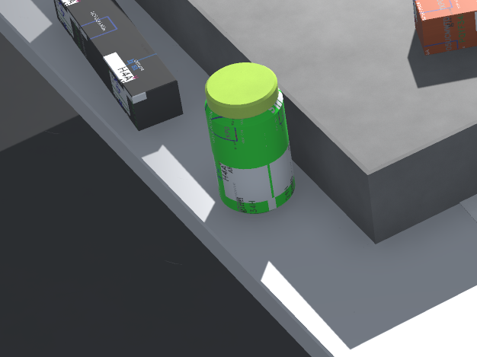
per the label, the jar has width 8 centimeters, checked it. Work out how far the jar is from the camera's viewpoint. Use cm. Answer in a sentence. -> It's 222 centimeters away.
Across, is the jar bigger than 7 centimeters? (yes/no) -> Yes.
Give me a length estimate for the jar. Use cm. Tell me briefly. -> 16 centimeters.
